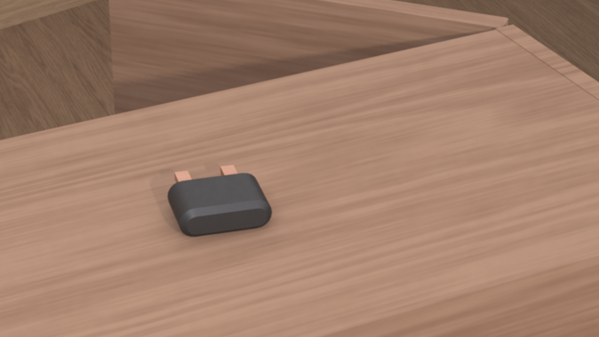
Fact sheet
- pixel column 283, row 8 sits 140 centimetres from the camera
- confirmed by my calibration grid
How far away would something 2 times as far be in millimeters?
2800
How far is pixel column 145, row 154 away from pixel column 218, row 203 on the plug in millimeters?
112
